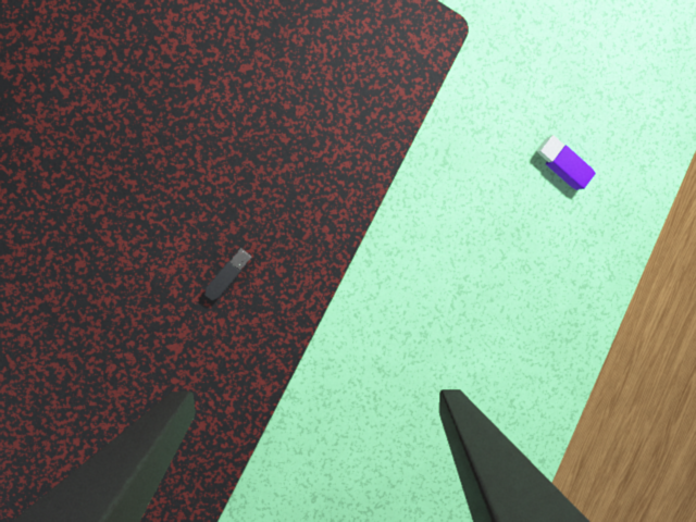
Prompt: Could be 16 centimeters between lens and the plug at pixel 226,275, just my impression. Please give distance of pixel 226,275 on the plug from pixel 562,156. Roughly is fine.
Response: Roughly 33 centimeters

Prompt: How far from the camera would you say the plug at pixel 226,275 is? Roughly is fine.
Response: Roughly 37 centimeters

